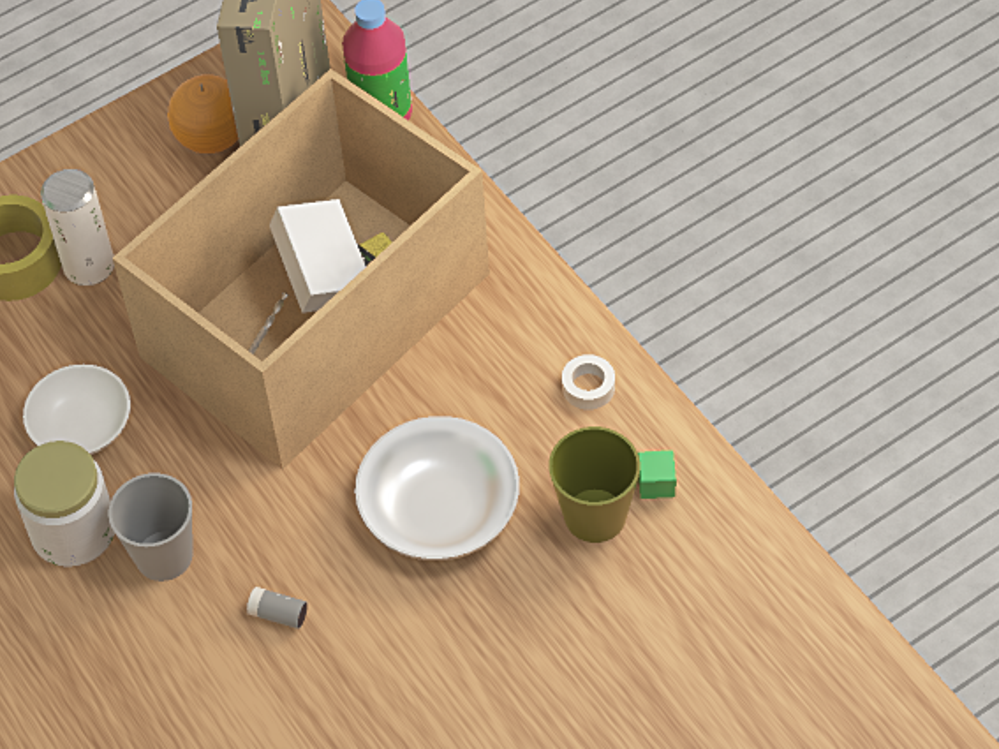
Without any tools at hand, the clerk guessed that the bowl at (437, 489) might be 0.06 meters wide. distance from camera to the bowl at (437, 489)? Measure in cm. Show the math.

Actual span ≈ 15.2 cm
Edge pixels: (356, 488), (518, 488)
Apparent span = 518 - 356 = 162 px
Focal length ≈ 2510 px
Depth = focal length * actual span / apparent span = 2510 * 15.2 / 162 = 235.5 cm
